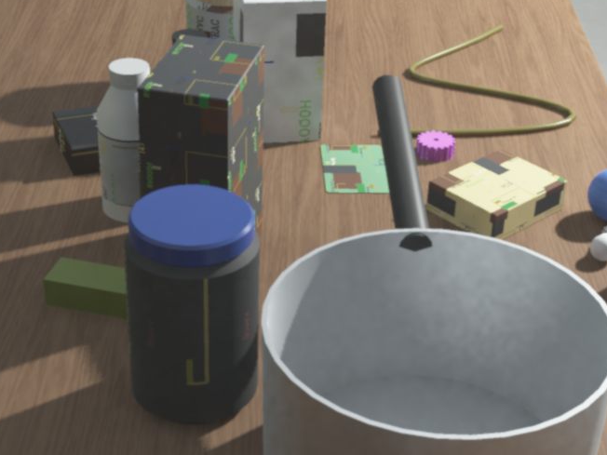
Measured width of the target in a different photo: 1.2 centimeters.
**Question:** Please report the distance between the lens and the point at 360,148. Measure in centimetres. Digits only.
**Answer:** 112

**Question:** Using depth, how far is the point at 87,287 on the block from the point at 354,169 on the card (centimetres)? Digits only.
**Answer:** 29.6

